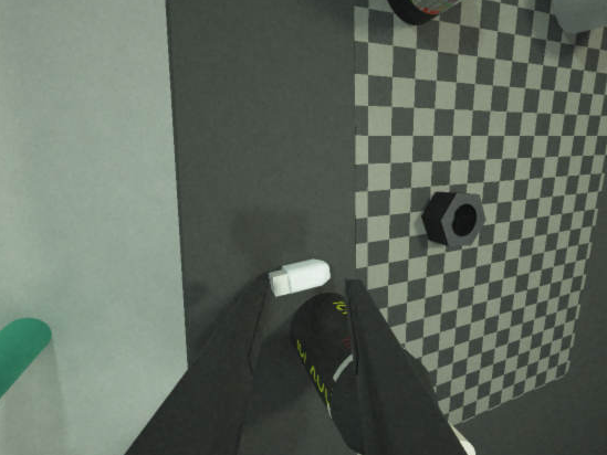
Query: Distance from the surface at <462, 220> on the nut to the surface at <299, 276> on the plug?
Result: 140 millimeters
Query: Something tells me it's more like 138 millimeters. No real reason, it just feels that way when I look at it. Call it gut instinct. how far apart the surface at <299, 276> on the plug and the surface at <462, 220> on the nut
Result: 140 millimeters
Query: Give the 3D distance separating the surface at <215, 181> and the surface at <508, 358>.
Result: 331 millimeters
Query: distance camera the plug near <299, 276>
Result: 173 millimeters
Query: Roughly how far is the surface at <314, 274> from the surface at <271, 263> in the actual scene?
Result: 29 millimeters
